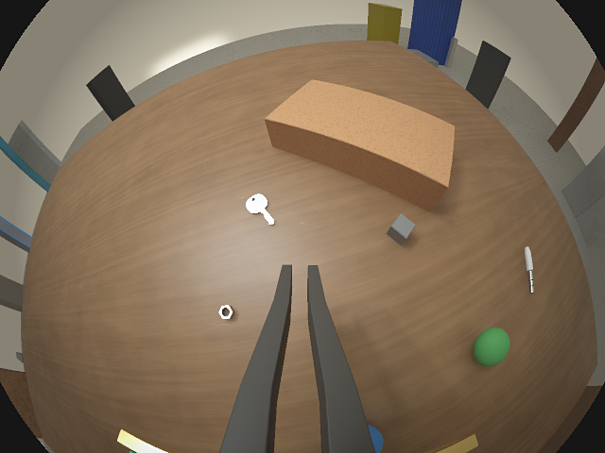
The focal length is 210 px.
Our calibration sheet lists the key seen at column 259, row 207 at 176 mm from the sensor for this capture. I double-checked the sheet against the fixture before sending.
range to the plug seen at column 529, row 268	117 mm.
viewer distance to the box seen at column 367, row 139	152 mm.
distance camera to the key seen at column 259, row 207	176 mm.
